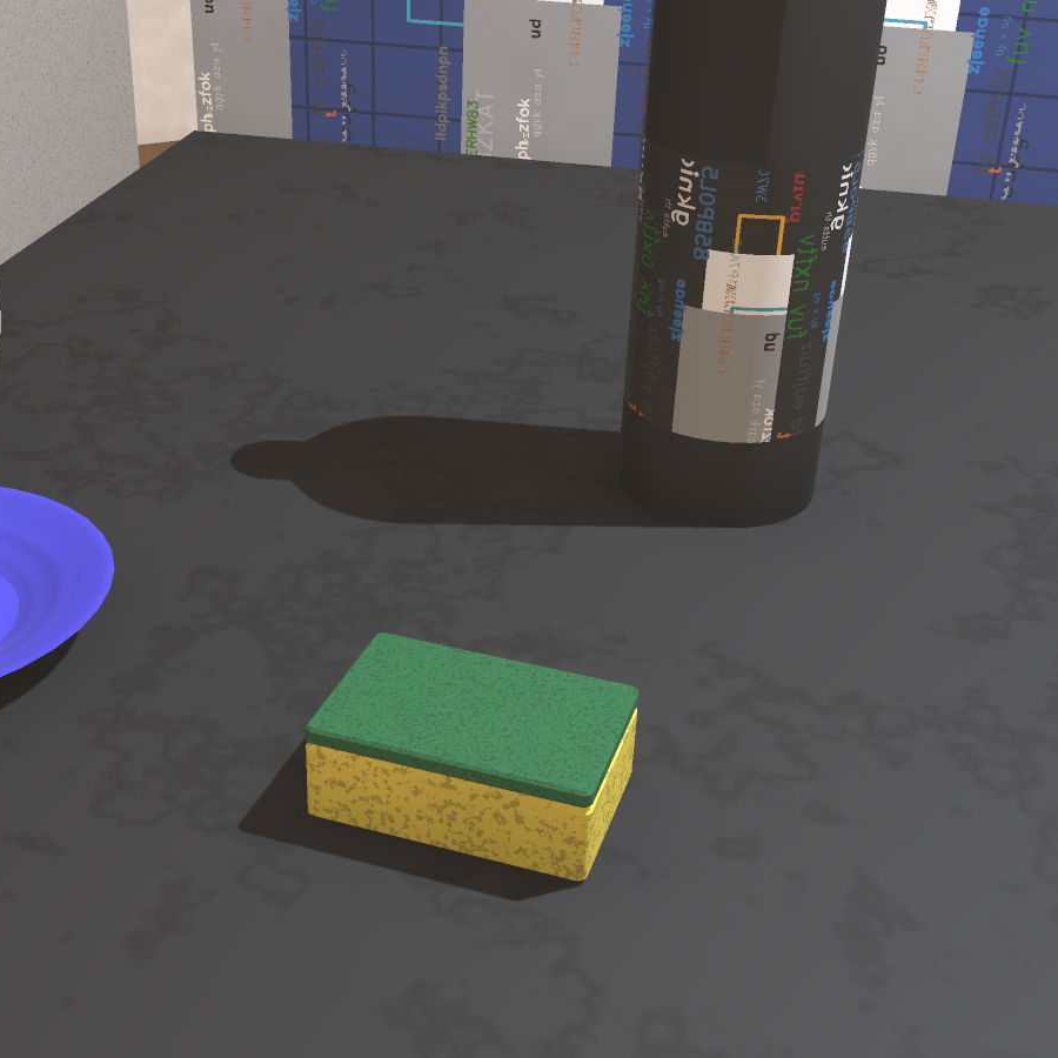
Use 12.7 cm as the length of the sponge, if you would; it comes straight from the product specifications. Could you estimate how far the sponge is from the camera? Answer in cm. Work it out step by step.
Actual size = 12.7 cm (your figure)
Edges: (315, 712), (624, 788)
Apparent size = sqrt((624 - 315)^2 + (788 - 712)^2) = 318 px
Focal length: about 1540 px
Distance from the camera = focal length * actual size / apparent size = 1540 * 12.7 / 318 = 61.5 cm
